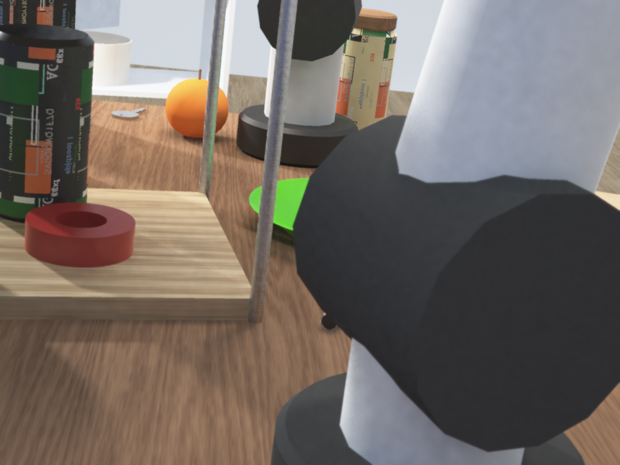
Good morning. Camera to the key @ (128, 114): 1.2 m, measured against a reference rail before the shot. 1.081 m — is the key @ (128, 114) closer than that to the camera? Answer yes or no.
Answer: No.
